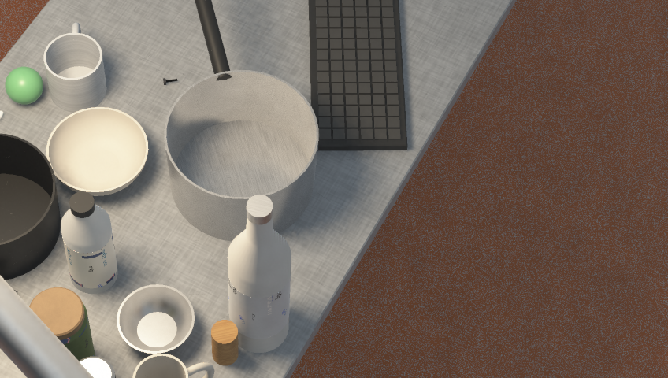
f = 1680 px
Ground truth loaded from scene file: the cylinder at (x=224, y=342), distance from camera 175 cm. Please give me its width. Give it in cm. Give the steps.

Depth: about 175.0 cm (your figure)
Endpoints: (212, 343), (237, 342)
Size in pixels = sqrt((237 - 212)^2 + (343 - 342)^2) = 25 px
Real size = depth * size in pixels / focal length = 175.0 * 25 / 1680 = 2.6 cm
